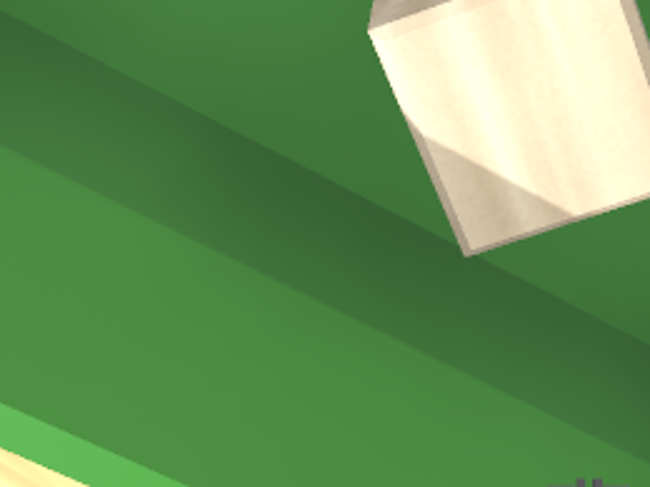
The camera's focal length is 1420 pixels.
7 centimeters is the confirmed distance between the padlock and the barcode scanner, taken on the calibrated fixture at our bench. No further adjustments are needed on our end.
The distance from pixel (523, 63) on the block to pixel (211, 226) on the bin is 5 centimeters.
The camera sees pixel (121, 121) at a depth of 21 centimeters.
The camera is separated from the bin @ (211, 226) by 20 centimeters.
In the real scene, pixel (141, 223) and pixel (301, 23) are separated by 4 centimeters, point to point.
